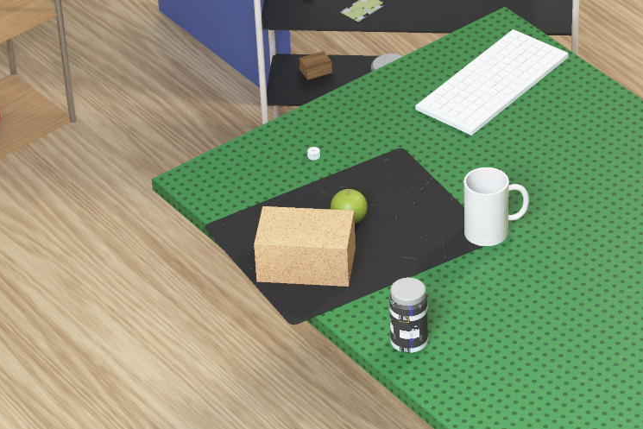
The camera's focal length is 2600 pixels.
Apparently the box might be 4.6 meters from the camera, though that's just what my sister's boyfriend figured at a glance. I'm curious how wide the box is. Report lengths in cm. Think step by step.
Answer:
Distance from the camera ≈ 442.4 cm
Edge pixels: (254, 243), (355, 248)
Apparent span = √((355 − 254)² + (248 − 243)²) = 101 px
Actual span = distance from the camera × apparent span / focal length = 442.4 × 101 / 2600 = 17.2 cm
